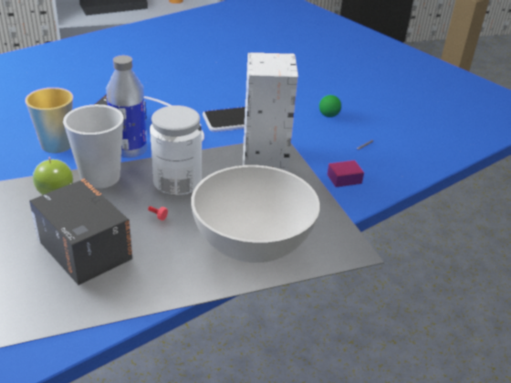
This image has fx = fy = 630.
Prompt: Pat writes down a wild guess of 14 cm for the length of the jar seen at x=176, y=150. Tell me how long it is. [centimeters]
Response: The true length of the jar seen at x=176, y=150, not its pixel size, is 13 cm.

